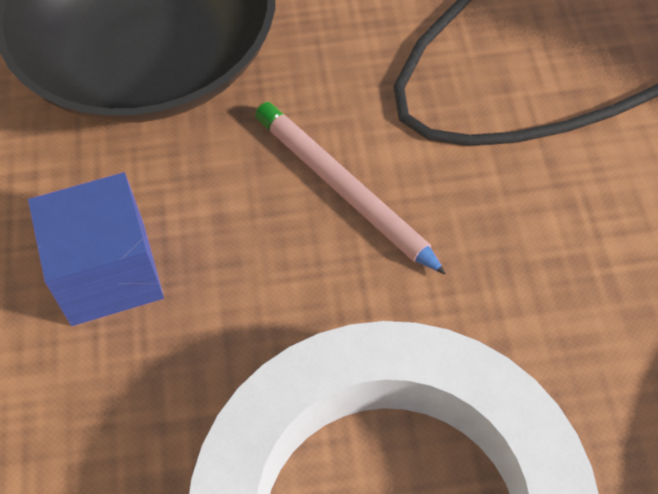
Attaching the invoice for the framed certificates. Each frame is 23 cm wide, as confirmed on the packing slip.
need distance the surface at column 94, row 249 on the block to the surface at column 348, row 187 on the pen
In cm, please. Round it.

9 cm

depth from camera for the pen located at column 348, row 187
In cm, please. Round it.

34 cm

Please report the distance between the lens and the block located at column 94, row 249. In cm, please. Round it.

30 cm

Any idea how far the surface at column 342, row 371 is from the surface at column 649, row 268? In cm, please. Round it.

12 cm

